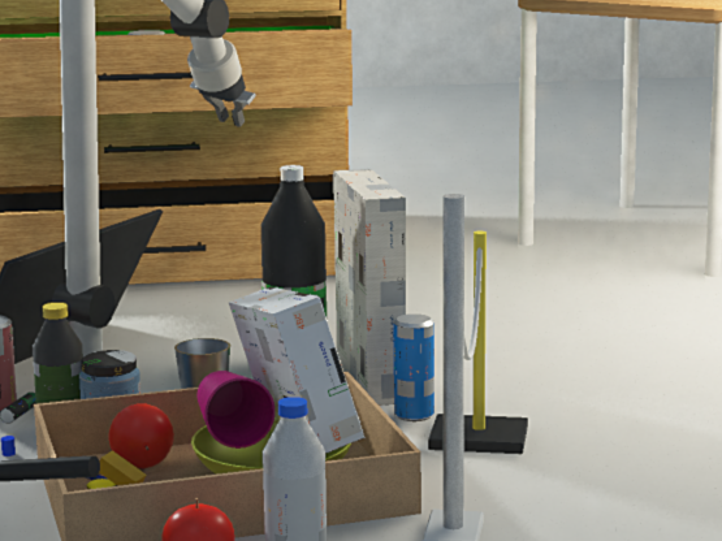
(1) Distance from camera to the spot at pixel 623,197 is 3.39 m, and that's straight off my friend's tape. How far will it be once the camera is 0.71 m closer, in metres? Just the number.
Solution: 2.68
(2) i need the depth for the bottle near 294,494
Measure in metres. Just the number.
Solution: 1.73
